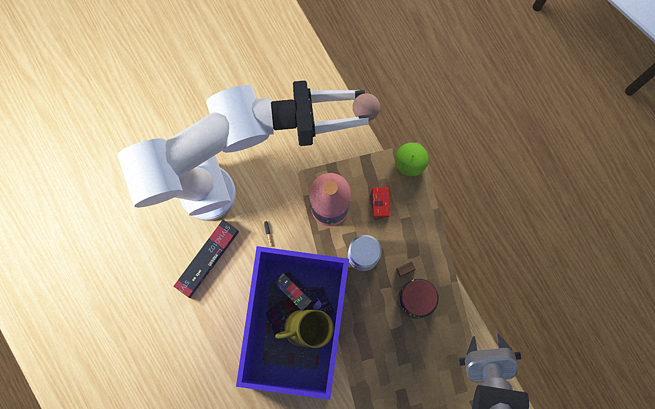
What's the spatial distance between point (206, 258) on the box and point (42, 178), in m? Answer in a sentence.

It comes to 0.44 m.

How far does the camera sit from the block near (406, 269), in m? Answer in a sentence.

It's 2.53 m away.

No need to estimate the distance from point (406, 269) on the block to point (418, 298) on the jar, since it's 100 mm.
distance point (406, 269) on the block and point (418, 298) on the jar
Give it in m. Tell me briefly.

Straight line: 0.1 m.

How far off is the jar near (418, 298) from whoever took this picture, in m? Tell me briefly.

2.39 m from the camera.

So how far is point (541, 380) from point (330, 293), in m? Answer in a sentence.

I get 0.92 m.

